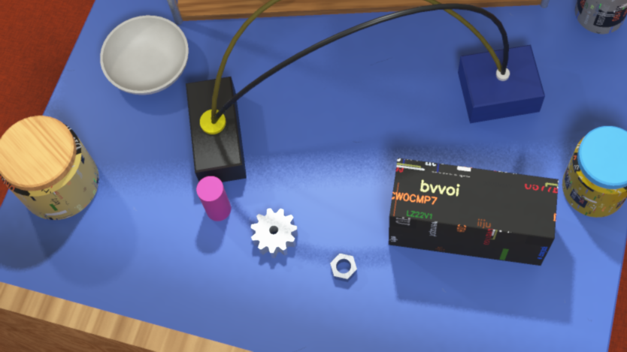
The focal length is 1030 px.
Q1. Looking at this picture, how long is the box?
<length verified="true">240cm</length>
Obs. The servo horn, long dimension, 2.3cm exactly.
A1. That 240cm doesn't fit this picture. I'd estimate 16.8cm.

